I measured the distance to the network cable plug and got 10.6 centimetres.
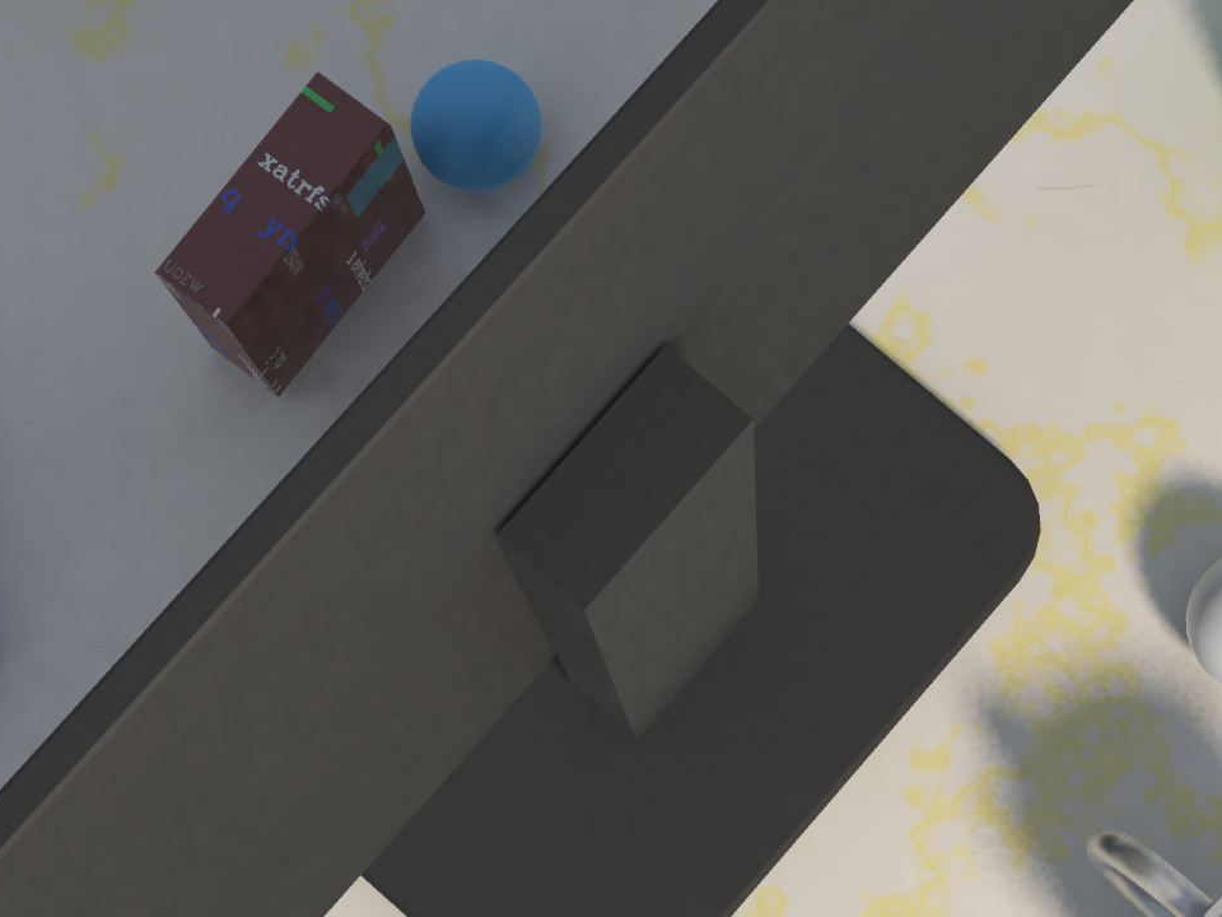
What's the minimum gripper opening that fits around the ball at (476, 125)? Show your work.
Depth: about 97.0 cm
Endpoints: (410, 125), (541, 125)
Size in pixels = 541 - 410 = 131 px
Focal length: about 3240 px
Real size = depth * size in pixels / focal length = 97.0 * 131 / 3240 = 3.9 cm
